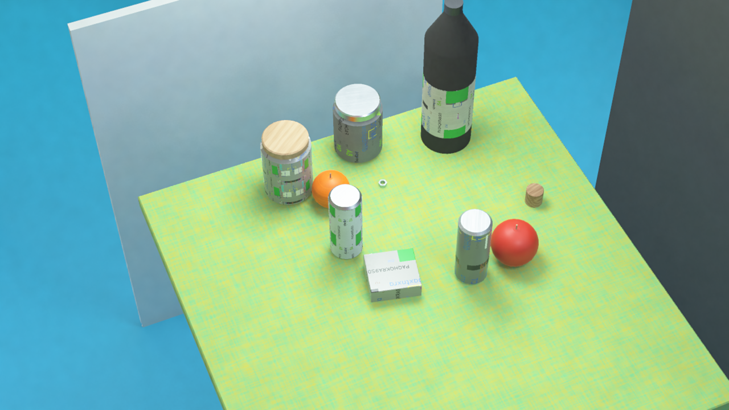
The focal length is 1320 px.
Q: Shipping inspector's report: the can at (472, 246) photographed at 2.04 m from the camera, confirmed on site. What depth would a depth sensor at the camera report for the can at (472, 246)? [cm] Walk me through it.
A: Depth ≈ 204.0 cm (from the question)
So the depth is 204.0 cm.
